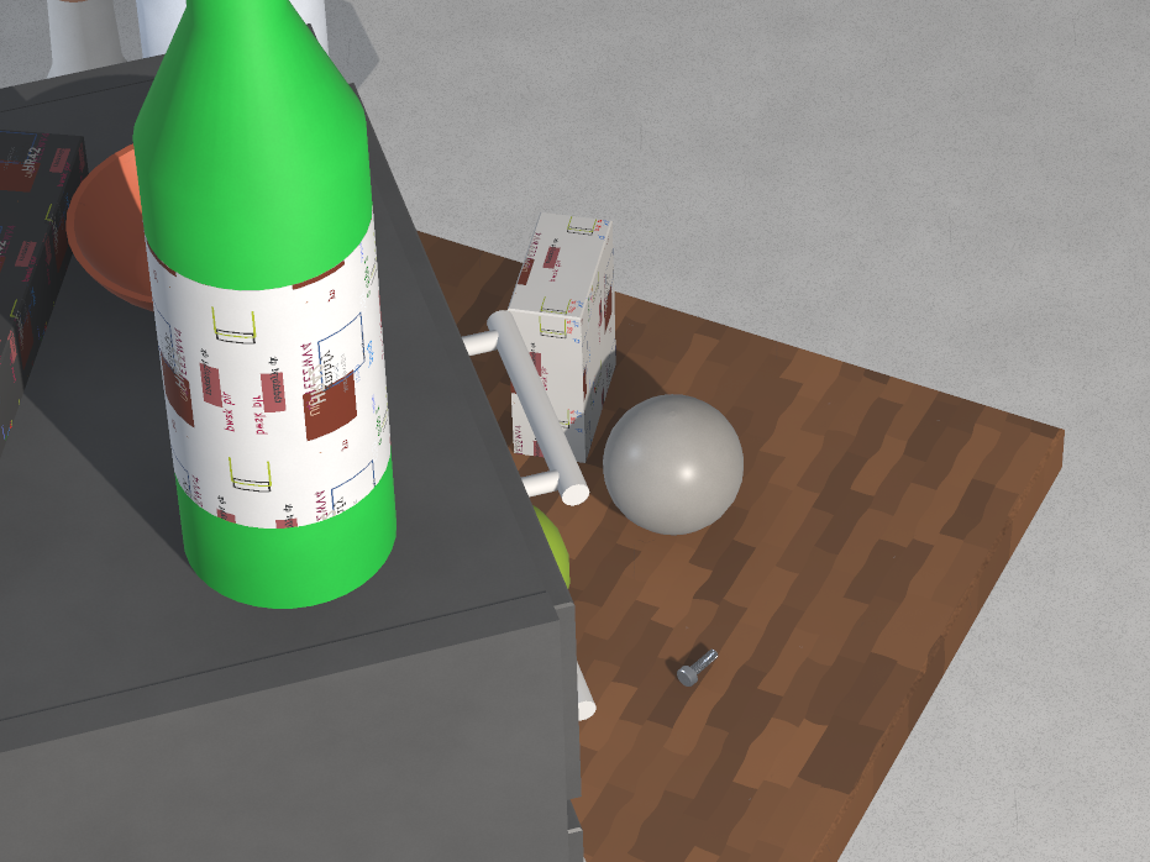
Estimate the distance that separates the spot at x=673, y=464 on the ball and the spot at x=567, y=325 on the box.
8 cm

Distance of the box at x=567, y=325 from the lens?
200 cm

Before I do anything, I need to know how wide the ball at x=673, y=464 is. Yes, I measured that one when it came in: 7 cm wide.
7 cm

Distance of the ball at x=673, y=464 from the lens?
212 cm

